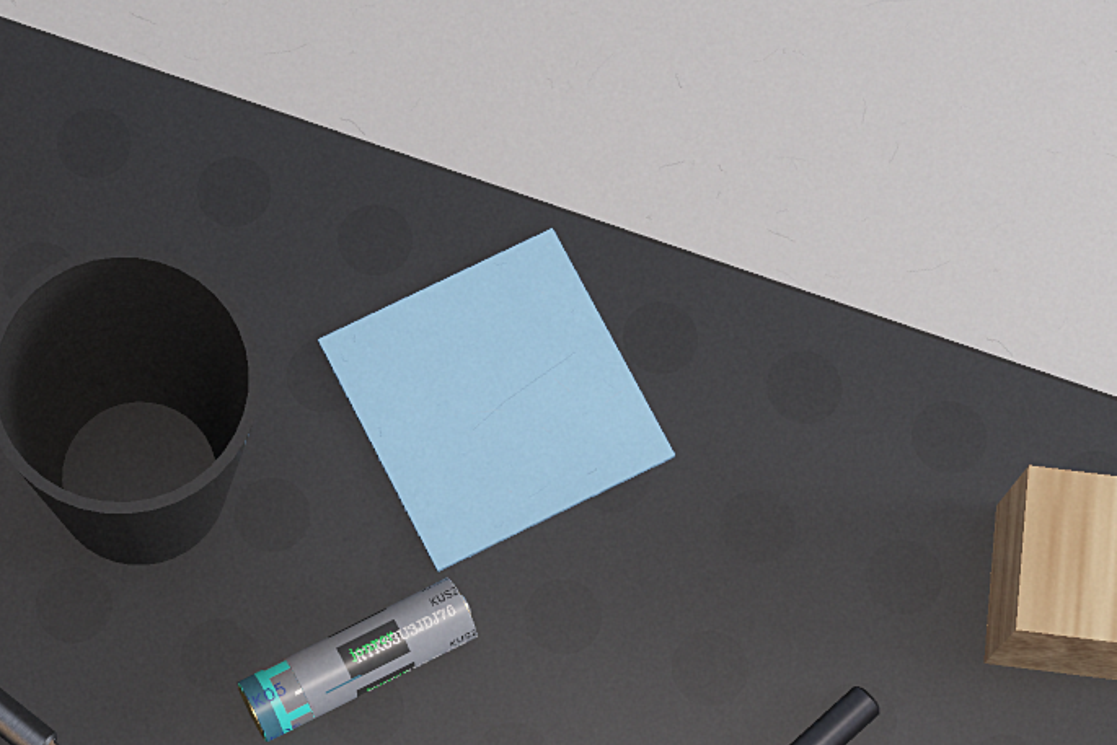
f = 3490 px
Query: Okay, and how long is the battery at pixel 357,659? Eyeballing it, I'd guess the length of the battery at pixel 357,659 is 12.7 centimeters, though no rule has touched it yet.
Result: Around 6.6 centimeters, longest side.
